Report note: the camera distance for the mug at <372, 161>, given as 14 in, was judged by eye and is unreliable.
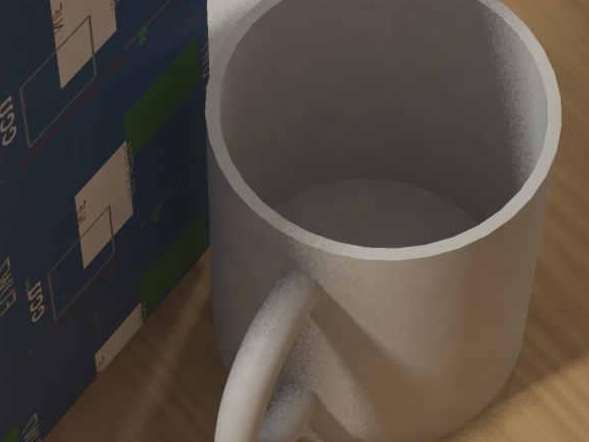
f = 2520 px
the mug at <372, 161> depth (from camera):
25.3 in
